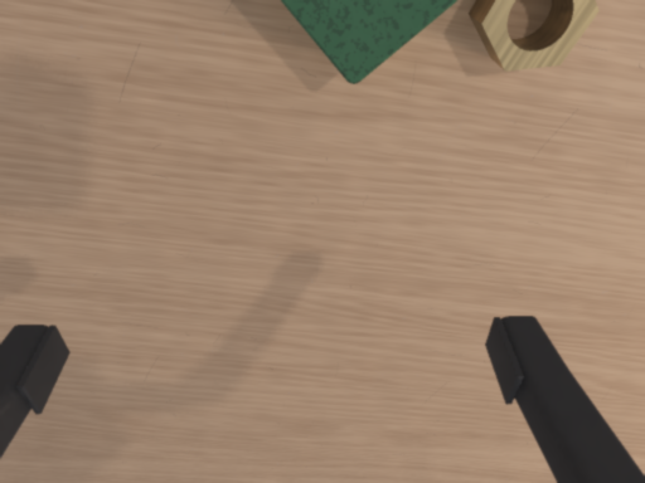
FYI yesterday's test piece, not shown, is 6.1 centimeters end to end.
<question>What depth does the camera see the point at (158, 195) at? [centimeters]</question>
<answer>21 centimeters</answer>
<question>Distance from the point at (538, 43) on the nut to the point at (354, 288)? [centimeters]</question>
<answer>13.3 centimeters</answer>
